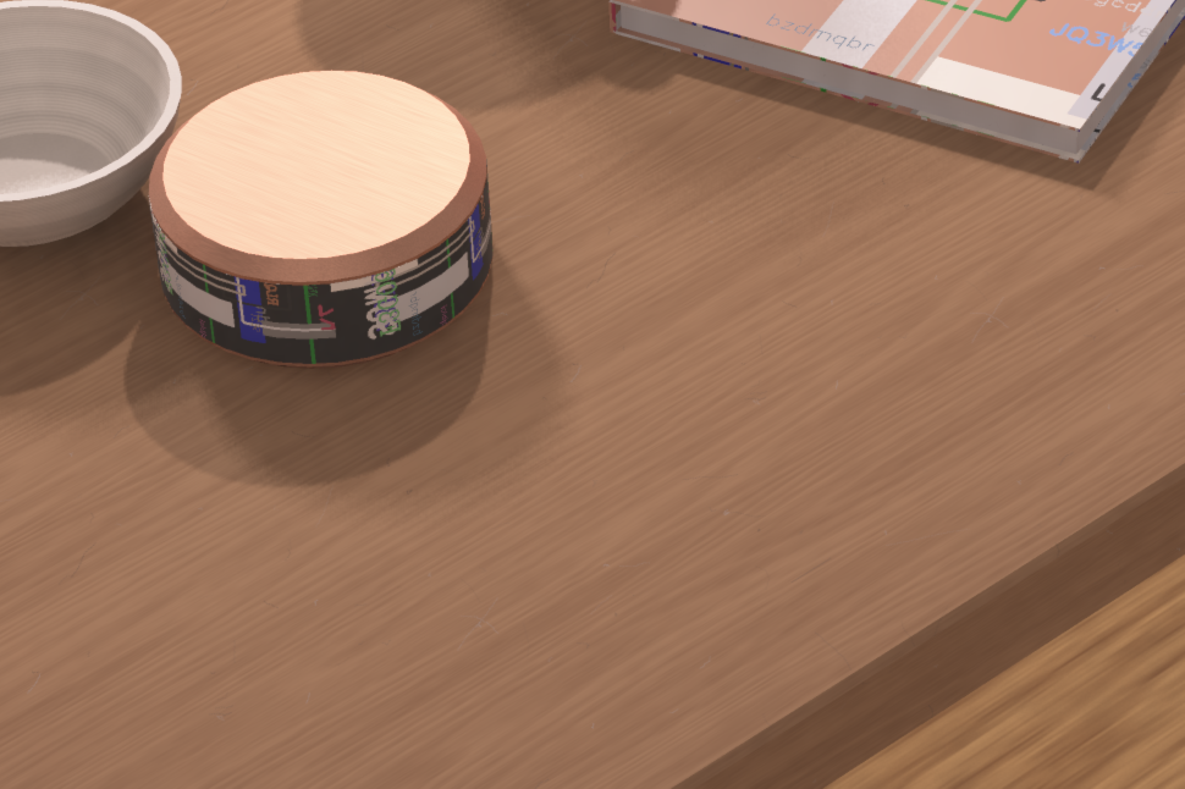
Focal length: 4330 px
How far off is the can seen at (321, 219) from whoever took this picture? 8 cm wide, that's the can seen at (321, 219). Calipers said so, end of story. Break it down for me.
Real size = 8.0 cm (given)
Opposite edges: (154, 231), (489, 207)
Size in pixels = sqrt((489 - 154)^2 + (231 - 207)^2) = 336 px
Depth = focal length * real size / size in pixels = 4330 * 8.0 / 336 = 103.1 cm
